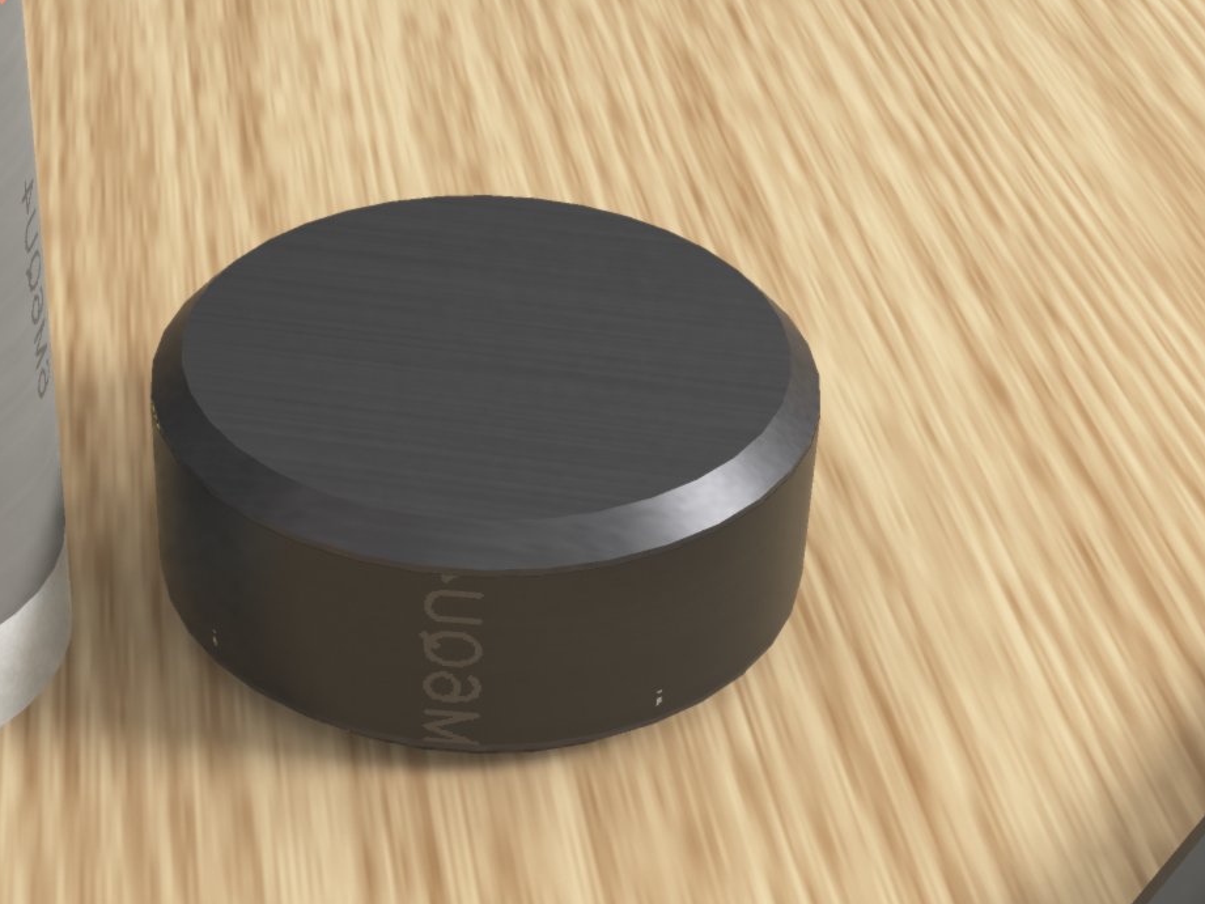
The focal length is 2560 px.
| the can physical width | 3.2in |
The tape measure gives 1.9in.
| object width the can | 1.9in |
